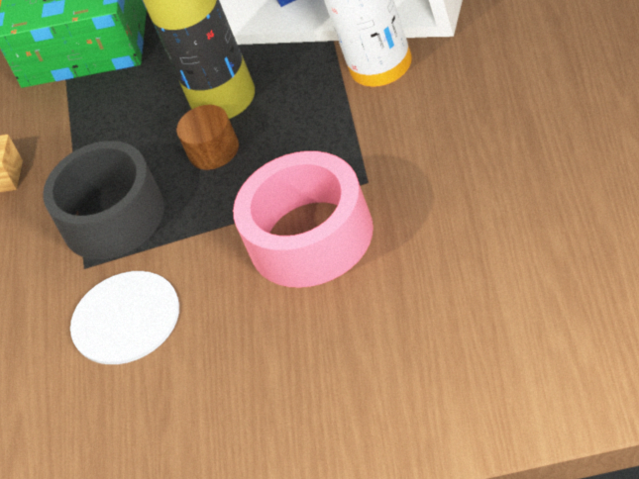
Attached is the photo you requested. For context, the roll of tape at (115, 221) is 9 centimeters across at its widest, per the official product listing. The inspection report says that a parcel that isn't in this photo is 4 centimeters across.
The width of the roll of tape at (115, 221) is 9 centimeters.
